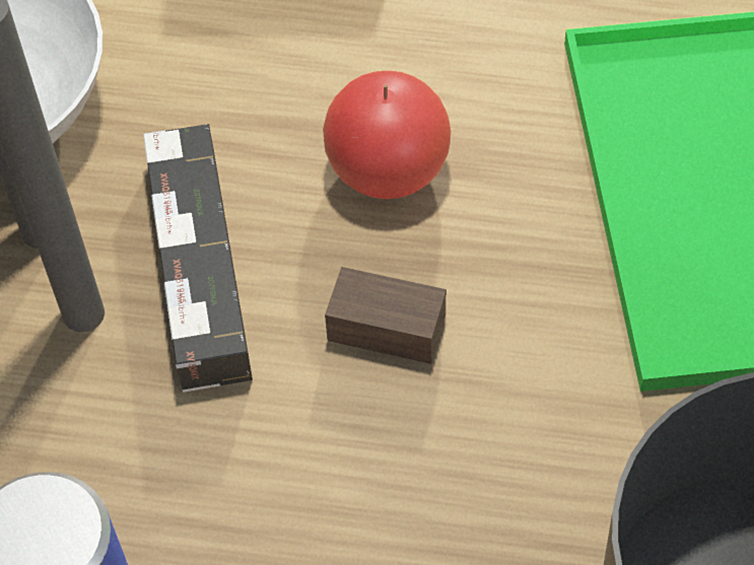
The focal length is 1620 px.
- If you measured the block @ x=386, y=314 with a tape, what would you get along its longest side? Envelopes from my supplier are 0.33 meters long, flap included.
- 0.072 meters
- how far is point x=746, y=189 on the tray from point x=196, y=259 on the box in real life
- 0.367 meters
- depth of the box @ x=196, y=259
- 1.017 meters
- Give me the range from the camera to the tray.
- 1.081 meters
